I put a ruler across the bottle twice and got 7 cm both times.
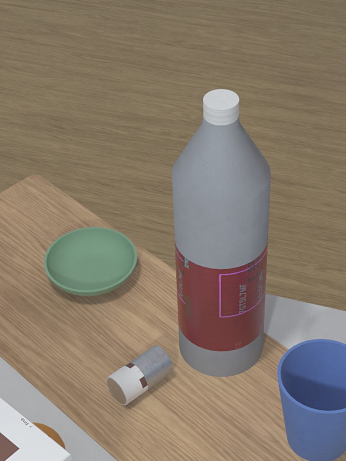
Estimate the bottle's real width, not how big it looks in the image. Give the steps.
Actual span ~ 7.0 cm, as given
No estimate is needed, so the answer is 7.0 cm.
